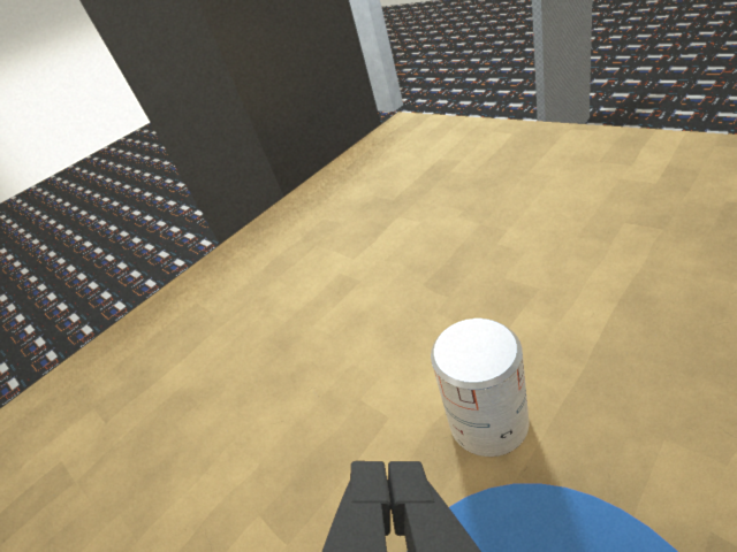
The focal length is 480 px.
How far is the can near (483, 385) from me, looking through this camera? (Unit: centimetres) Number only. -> 36.6
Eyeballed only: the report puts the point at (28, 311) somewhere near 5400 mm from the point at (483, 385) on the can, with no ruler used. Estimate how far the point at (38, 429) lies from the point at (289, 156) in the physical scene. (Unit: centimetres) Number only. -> 80.9
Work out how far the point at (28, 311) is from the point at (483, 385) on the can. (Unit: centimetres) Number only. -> 259.1
